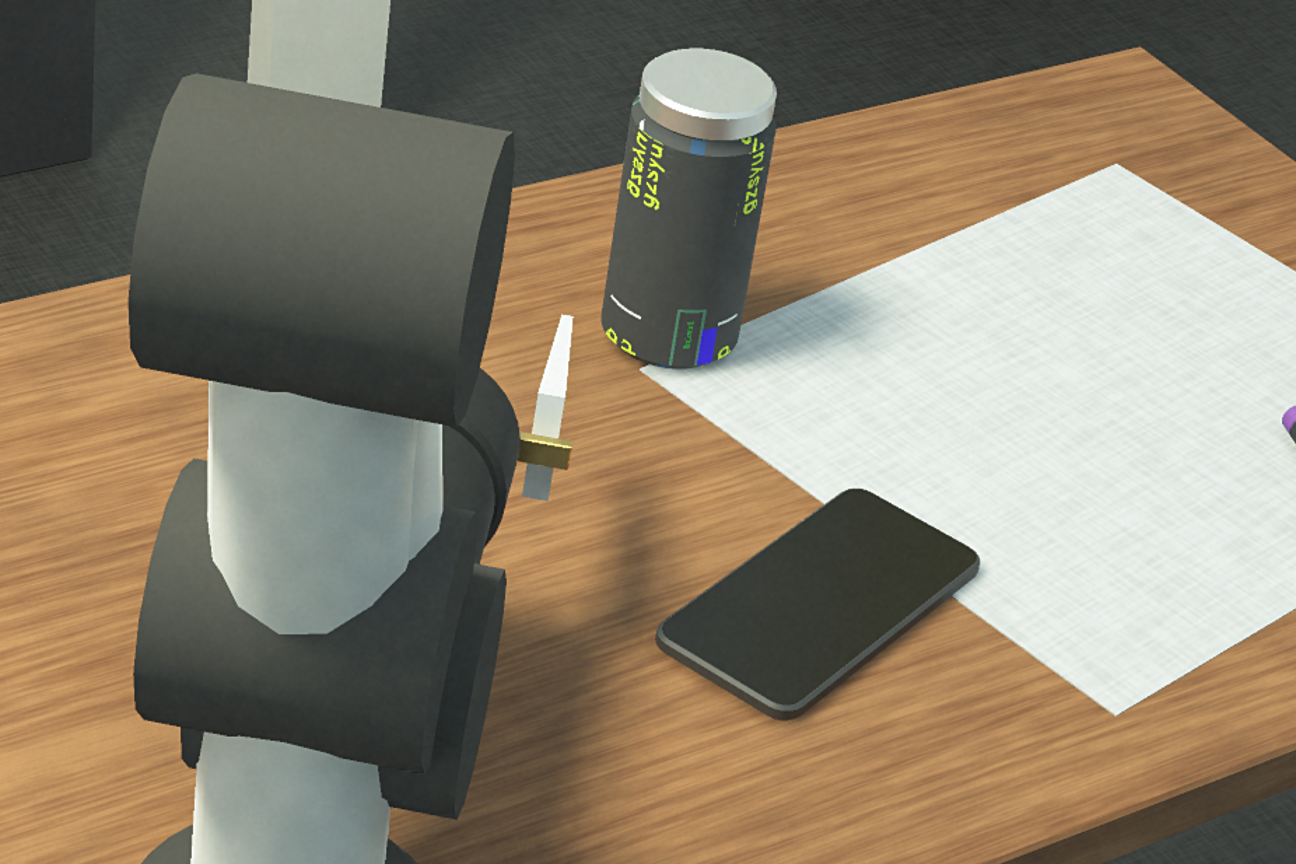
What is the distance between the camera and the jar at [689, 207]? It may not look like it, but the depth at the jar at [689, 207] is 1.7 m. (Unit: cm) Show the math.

Depth ≈ 170.0 cm (from the question)
Answer: 170.0 cm
